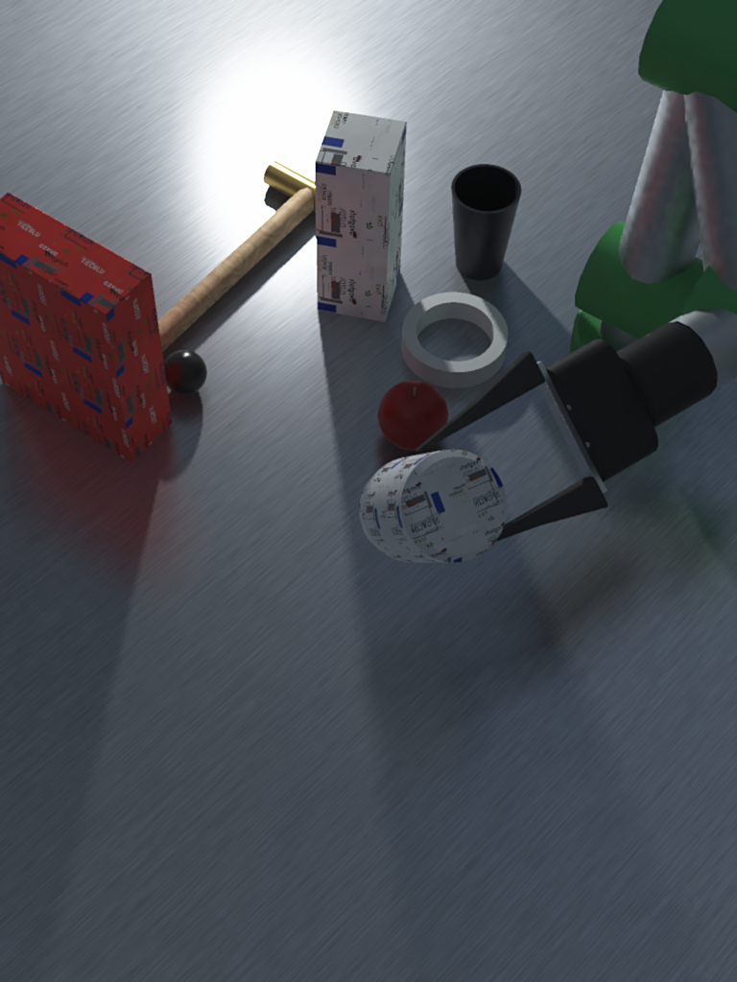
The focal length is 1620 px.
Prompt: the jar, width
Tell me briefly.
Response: Maybe 8 cm.

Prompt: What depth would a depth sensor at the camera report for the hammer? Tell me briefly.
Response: Depth: 163 cm.

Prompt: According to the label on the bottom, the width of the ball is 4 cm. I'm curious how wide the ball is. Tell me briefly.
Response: From what you told me, 4 cm.

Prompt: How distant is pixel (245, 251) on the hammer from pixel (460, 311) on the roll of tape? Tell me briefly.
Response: It comes to 23 cm.

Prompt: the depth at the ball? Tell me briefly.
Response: The depth is 157 cm.

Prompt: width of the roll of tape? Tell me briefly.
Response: 10 cm

